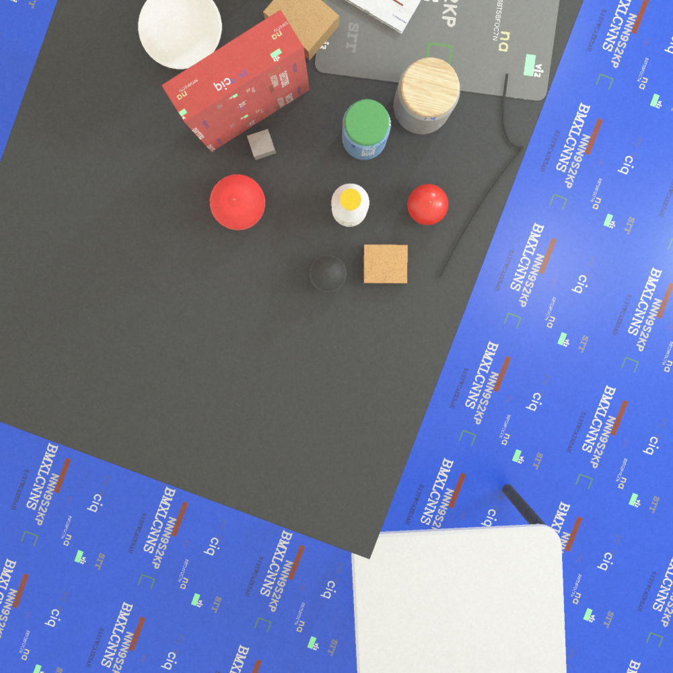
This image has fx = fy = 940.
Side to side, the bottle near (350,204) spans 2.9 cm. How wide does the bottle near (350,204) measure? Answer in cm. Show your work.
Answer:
Physical size = 2.9 cm, as given
So the width is 2.9 cm.
